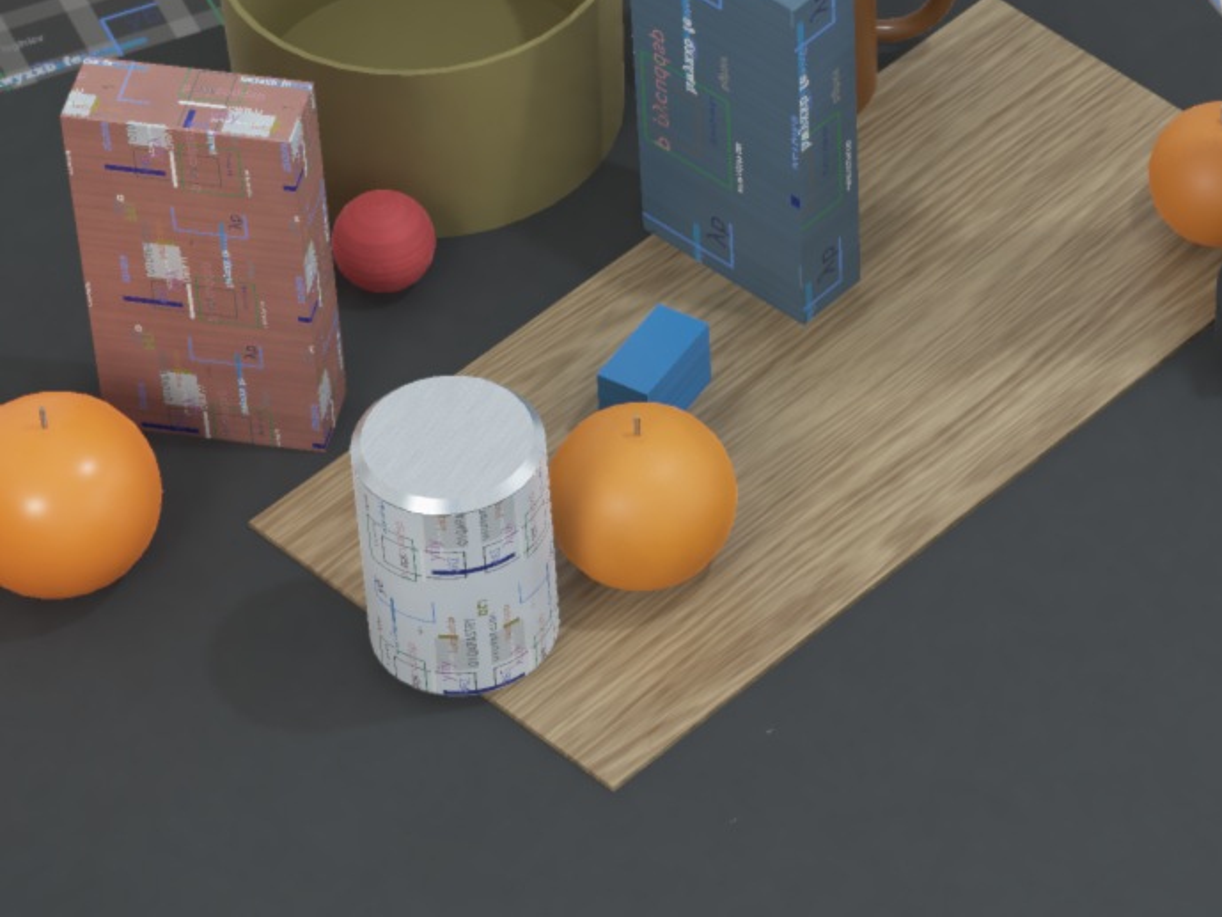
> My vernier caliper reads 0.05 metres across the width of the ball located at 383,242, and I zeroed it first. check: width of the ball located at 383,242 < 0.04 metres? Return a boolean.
false
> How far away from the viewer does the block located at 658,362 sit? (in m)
around 2.93 metres
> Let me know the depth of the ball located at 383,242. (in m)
around 2.99 metres
